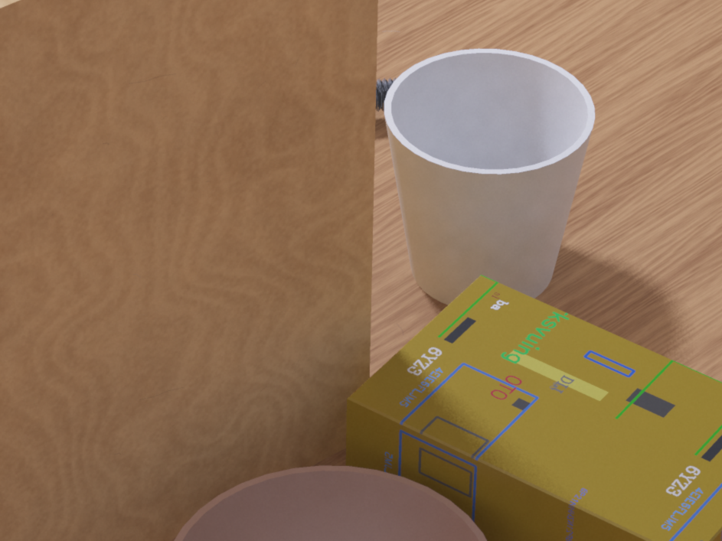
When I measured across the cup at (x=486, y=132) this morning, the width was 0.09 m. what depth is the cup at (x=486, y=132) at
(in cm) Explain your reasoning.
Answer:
Actual span ≈ 9.0 cm (from the question)
Opposite edges: (396, 182), (581, 167)
Span in the image = sqrt((581 - 396)^2 + (182 - 167)^2) = 186 px
Focal length ≈ 3370 px
Depth = focal length * actual span / span in the image = 3370 * 9.0 / 186 = 163.1 cm
